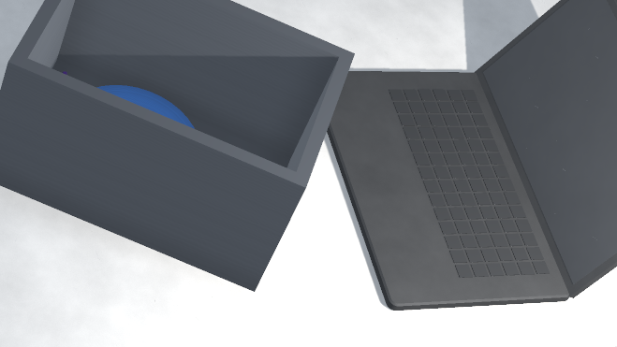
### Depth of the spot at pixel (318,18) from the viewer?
202 cm

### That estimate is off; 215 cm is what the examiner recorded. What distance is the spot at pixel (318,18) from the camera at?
215 cm

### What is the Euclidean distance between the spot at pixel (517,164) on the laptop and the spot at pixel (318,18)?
31 cm

